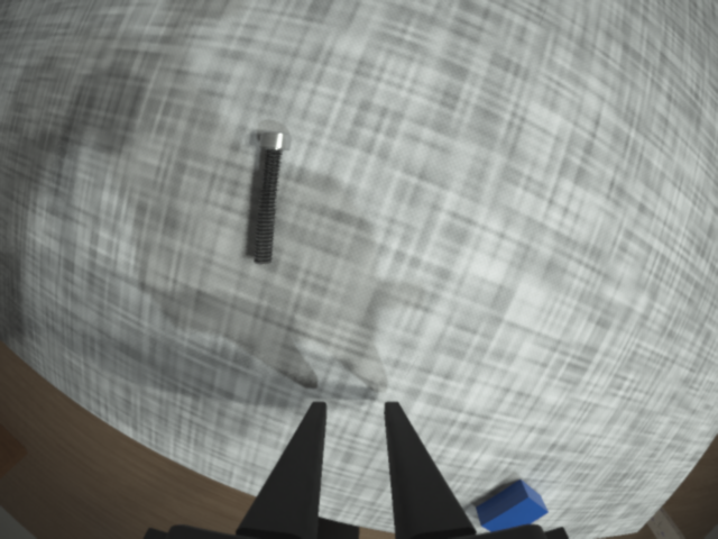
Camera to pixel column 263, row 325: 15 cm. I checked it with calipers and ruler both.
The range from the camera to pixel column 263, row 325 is 15 cm.
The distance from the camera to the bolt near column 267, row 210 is 13 cm.
